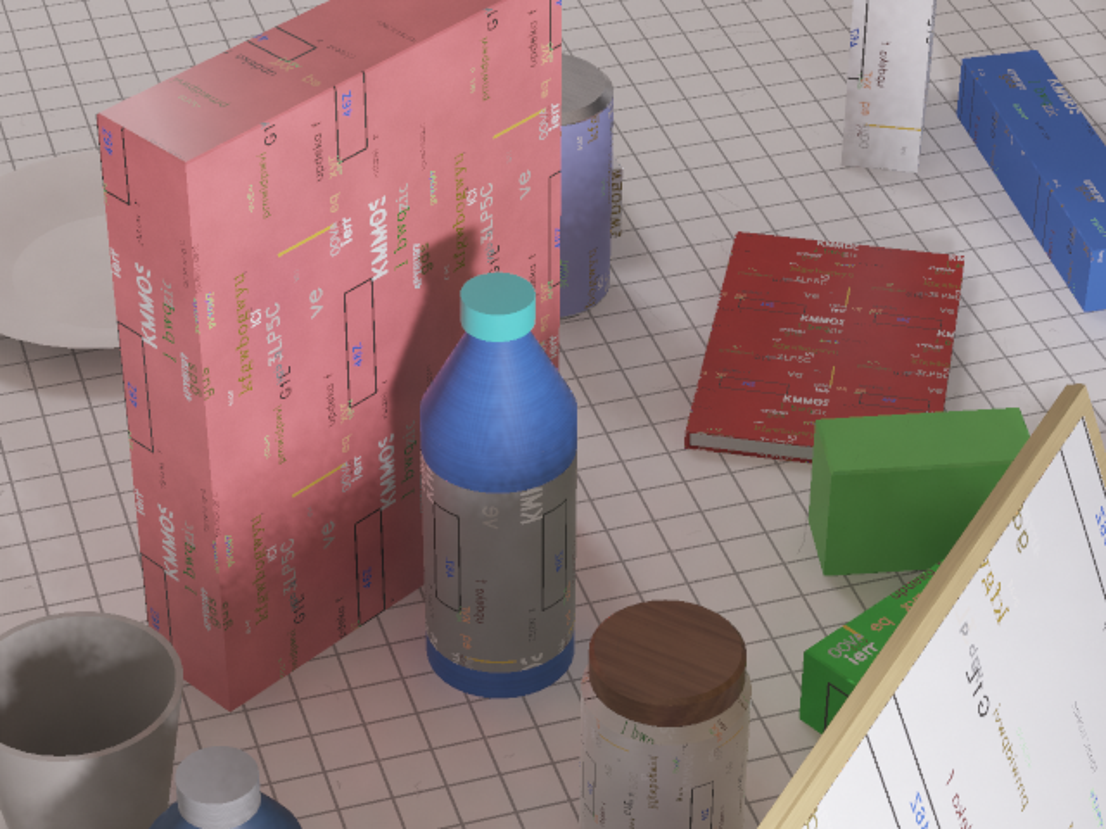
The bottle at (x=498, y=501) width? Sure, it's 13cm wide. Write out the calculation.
True span = 13.0 cm (given)
No estimate is needed, so the answer is 13.0 cm.
